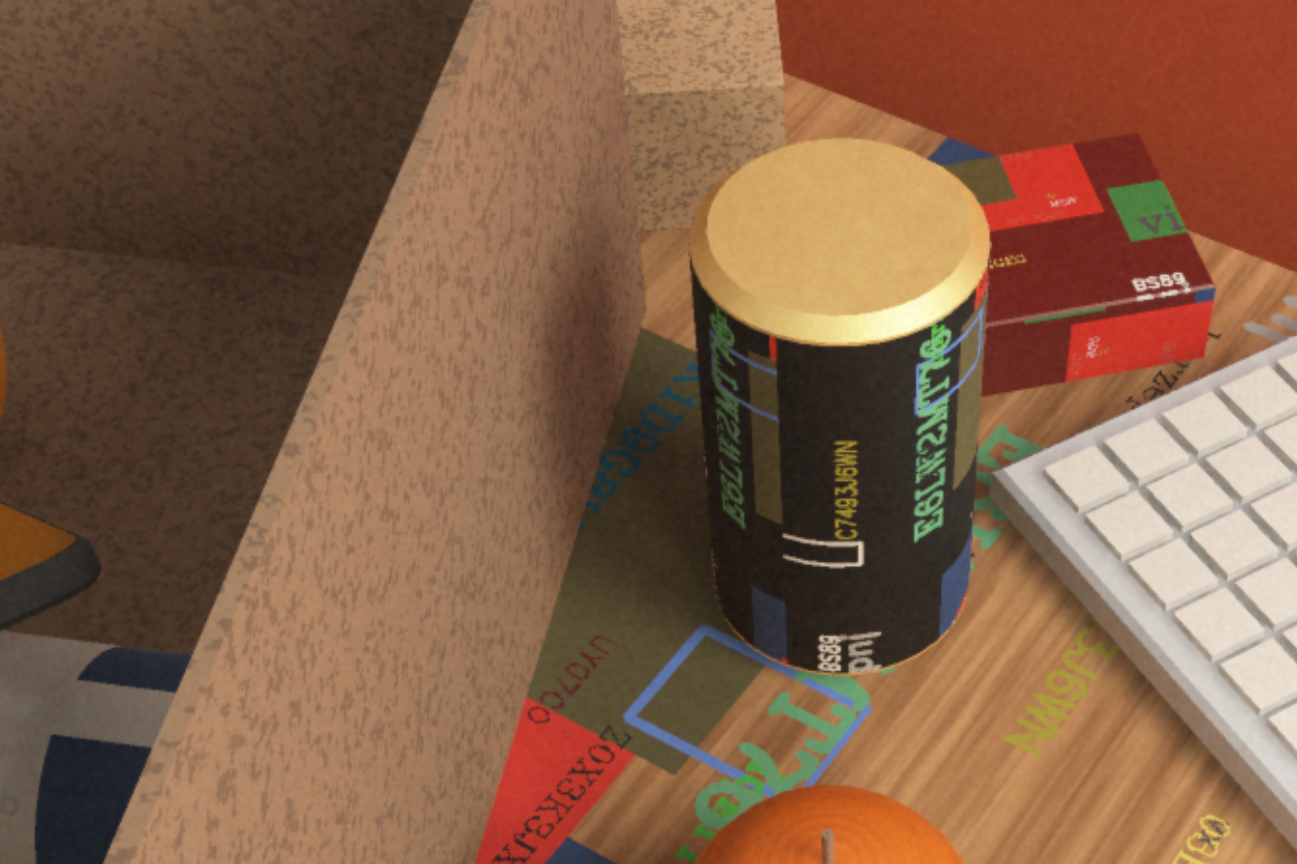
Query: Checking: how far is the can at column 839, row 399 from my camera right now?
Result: 19.2 inches
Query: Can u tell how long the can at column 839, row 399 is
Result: 5.2 inches
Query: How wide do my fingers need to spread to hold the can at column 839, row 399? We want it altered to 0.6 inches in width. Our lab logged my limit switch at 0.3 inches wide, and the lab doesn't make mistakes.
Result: 2.5 inches
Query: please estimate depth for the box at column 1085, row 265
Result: 24.4 inches
